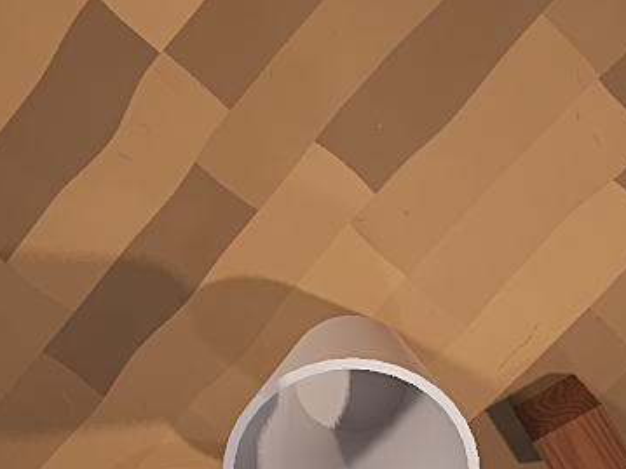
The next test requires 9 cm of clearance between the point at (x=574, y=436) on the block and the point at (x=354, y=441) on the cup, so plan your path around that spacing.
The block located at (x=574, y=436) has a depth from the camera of 21 cm.
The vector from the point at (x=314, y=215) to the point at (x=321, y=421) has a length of 8 cm.
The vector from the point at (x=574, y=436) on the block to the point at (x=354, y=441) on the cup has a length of 8 cm.
